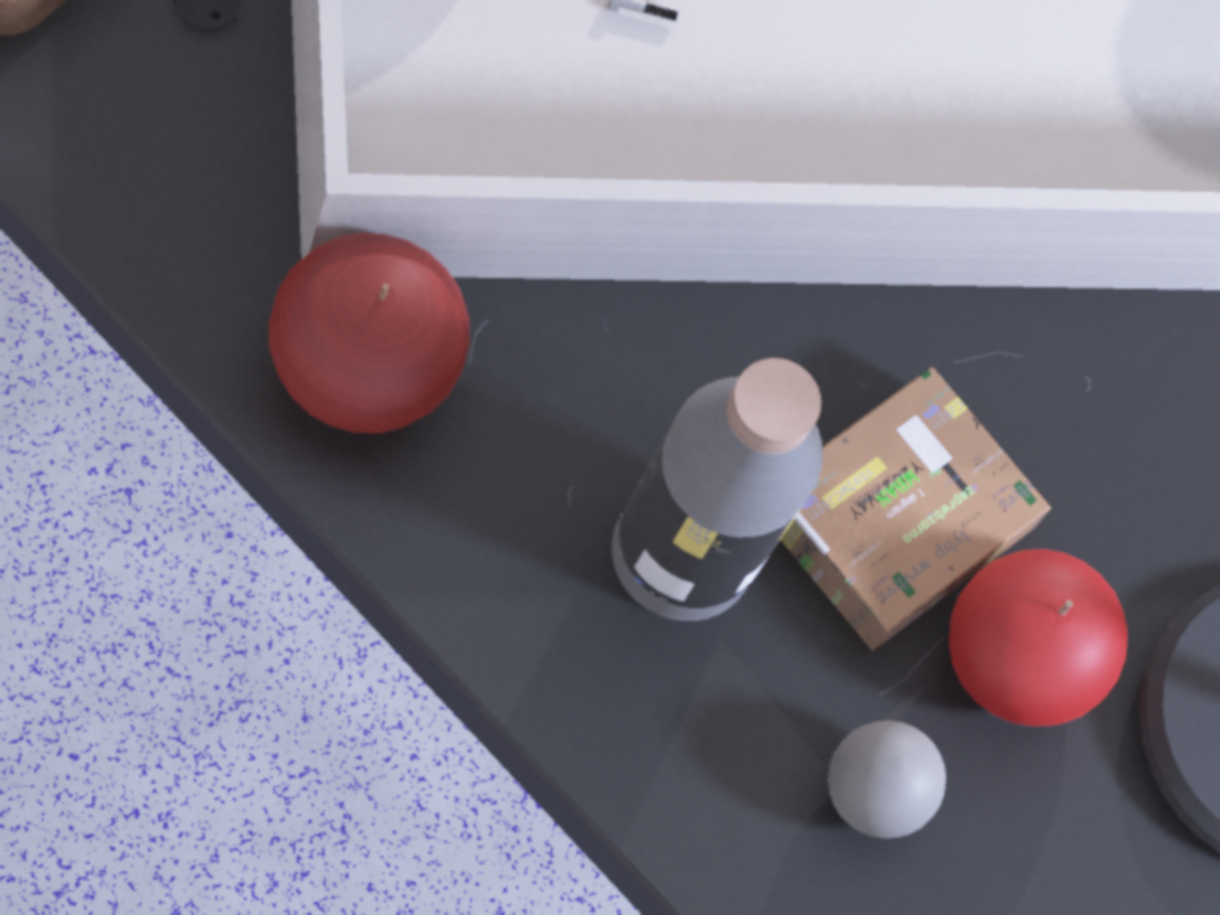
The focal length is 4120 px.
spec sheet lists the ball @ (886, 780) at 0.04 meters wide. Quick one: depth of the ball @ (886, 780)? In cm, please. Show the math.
Physical span = 4.0 cm (your figure)
Opposite edges: (845, 738), (927, 820)
Apparent span = sqrt((927 - 845)^2 + (820 - 738)^2) = 116 px
Distance = focal length * physical span / apparent span = 4120 * 4.0 / 116 = 142.1 cm
